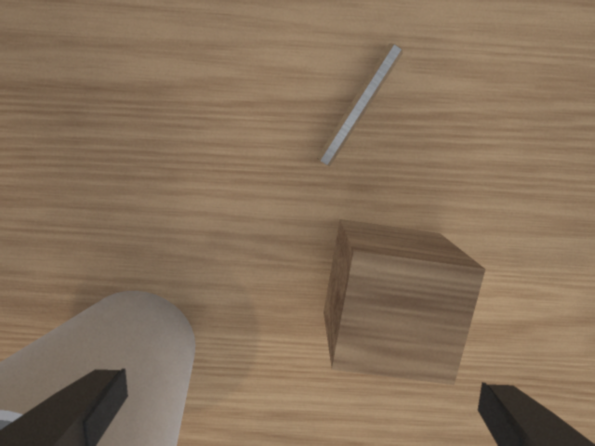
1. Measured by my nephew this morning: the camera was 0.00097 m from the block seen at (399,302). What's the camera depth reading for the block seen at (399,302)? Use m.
Roughly 0.157 m. The 0.00097 m figure must have the wrong number or unit.
